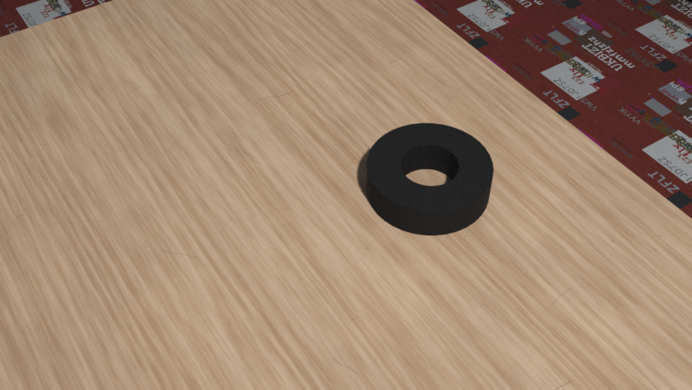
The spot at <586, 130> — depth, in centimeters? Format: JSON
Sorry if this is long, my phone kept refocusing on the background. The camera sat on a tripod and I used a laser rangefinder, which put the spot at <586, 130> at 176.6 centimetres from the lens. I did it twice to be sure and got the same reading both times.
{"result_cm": 176.6}
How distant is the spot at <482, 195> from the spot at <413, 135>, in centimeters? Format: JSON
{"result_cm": 6.9}
